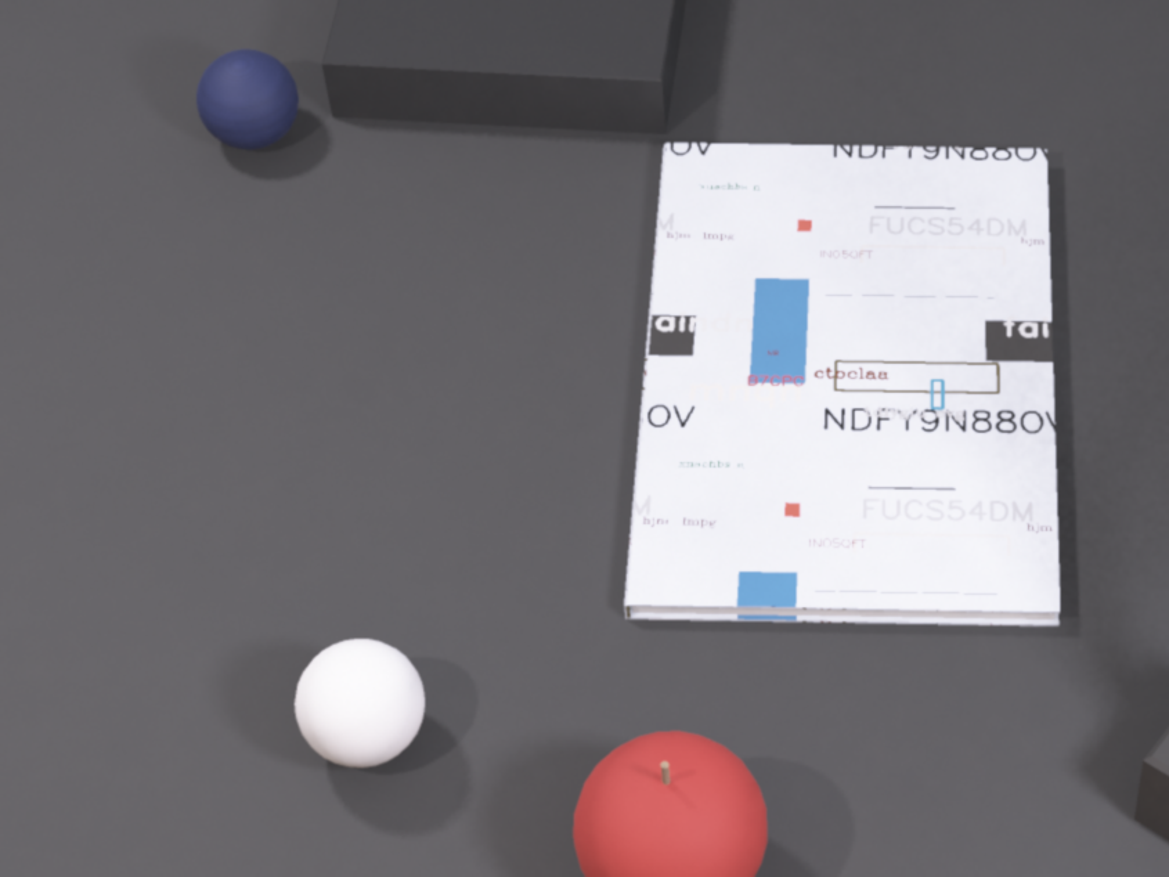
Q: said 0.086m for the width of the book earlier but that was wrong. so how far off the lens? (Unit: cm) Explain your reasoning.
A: Real span: about 15.2 cm
Edge pixels: (643, 380), (1052, 387)
Span in pixels = sqrt((1052 - 643)^2 + (387 - 380)^2) = 409 px
Focal length: about 2880 px
Depth = focal length * real span / span in pixels = 2880 * 15.2 / 409 = 107.0 cm
